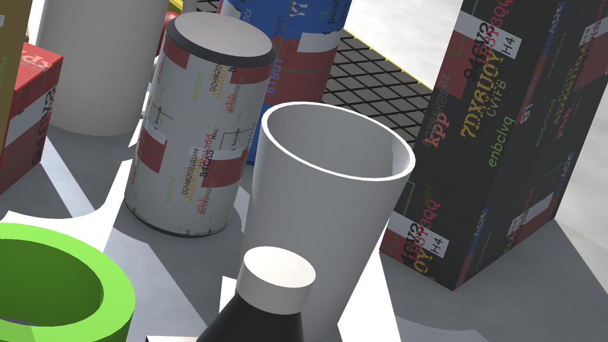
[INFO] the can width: 6.5 cm.
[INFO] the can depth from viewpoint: 91.8 cm.
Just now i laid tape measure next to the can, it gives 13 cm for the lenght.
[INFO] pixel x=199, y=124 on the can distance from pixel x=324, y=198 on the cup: 11.1 cm.
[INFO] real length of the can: 13 cm.
